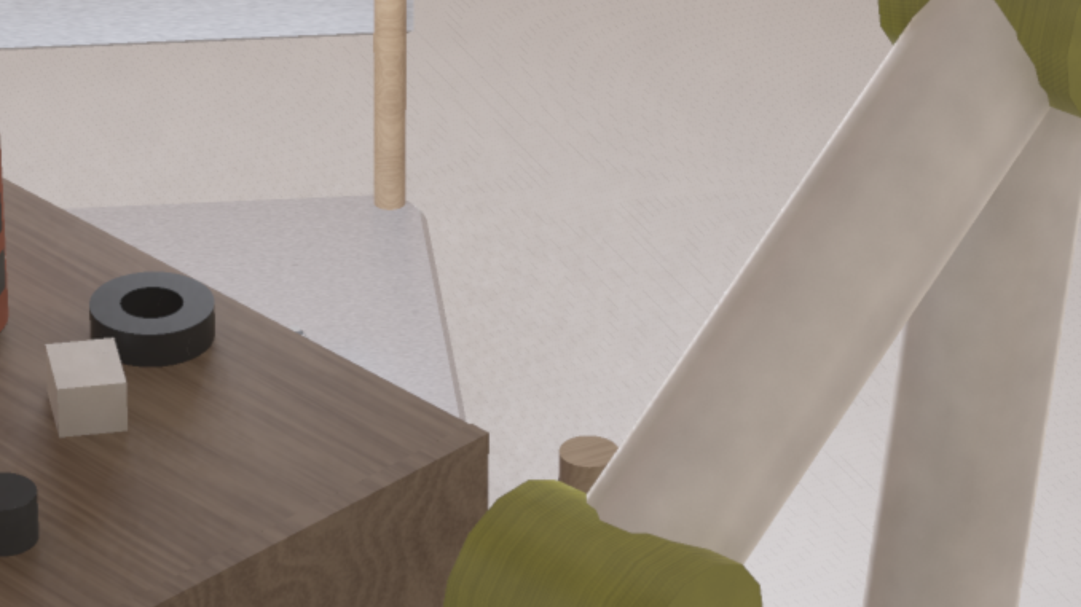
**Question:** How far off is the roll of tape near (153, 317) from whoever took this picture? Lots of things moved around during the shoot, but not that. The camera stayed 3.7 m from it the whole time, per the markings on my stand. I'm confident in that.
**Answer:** 3.7 m

